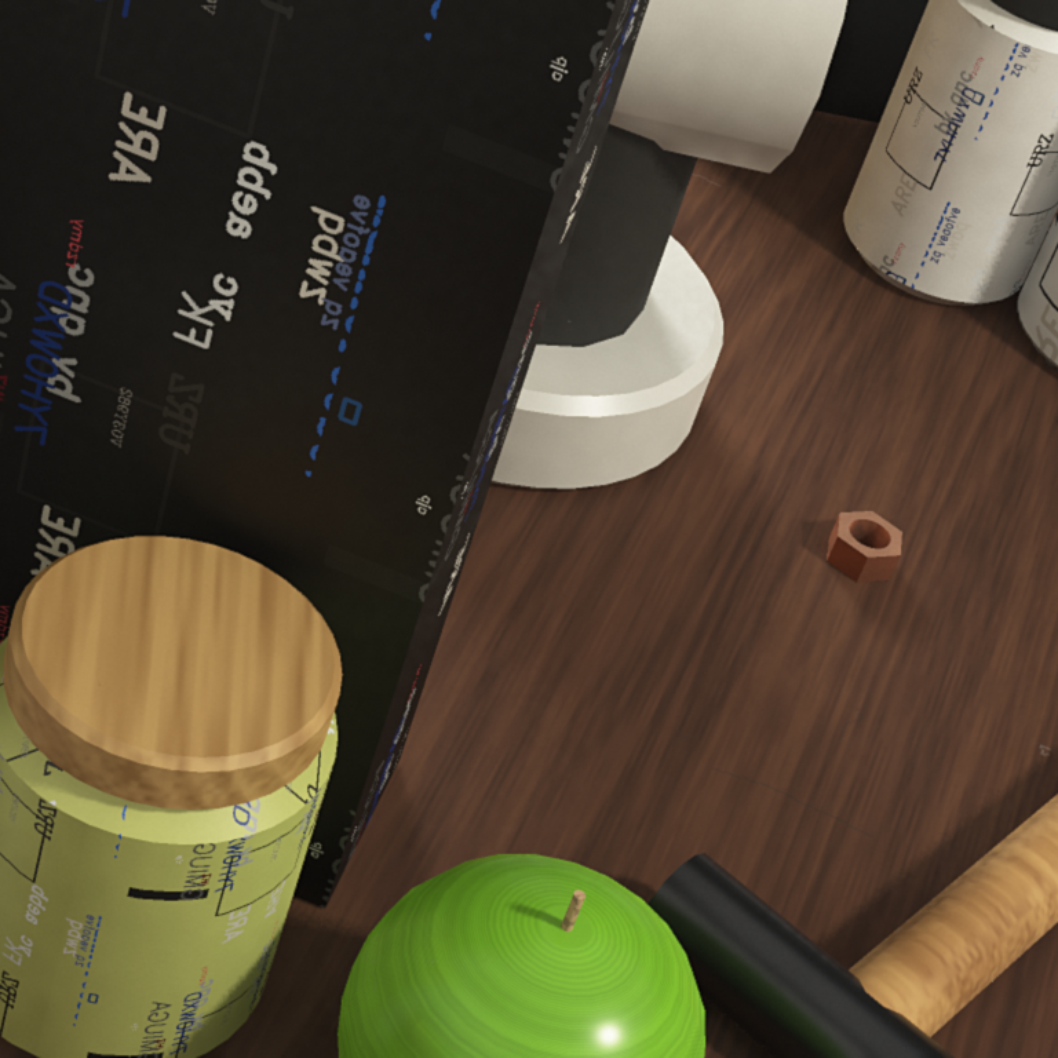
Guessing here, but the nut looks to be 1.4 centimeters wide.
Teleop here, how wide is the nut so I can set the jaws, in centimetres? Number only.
2
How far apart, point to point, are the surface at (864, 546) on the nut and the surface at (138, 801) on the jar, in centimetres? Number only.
31.1
